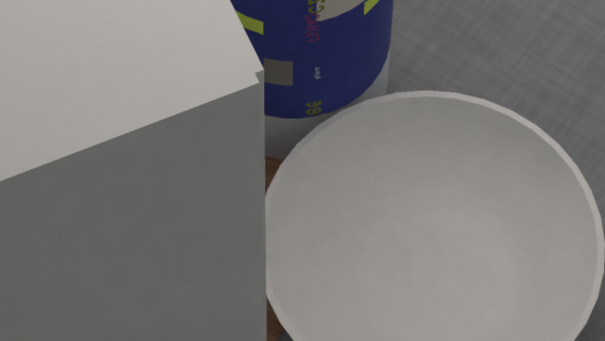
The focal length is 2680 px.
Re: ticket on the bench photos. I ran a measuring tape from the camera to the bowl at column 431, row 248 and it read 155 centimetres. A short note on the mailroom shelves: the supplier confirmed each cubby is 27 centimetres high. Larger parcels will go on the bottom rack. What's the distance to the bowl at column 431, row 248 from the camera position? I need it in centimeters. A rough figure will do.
155 centimetres
